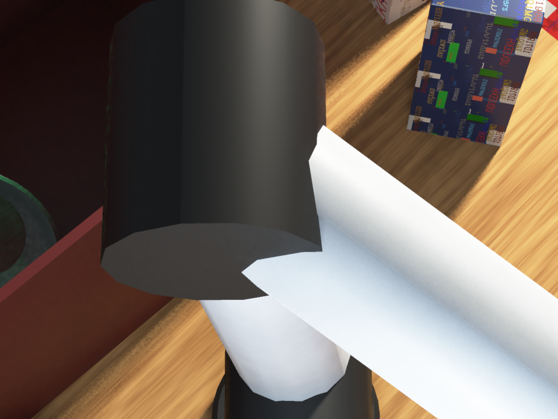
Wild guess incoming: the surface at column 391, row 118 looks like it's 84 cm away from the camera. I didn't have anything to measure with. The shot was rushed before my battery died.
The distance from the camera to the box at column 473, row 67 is 100 cm.
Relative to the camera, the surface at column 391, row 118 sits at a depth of 112 cm.
